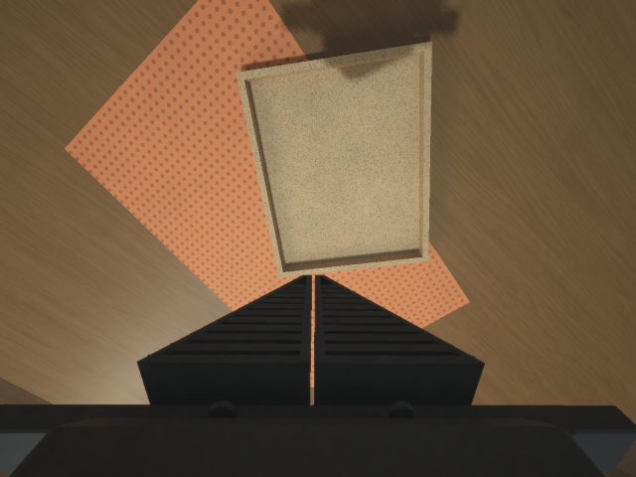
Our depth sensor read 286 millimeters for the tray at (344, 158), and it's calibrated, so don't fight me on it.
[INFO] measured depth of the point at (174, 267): 341 millimeters
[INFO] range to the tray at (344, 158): 286 millimeters
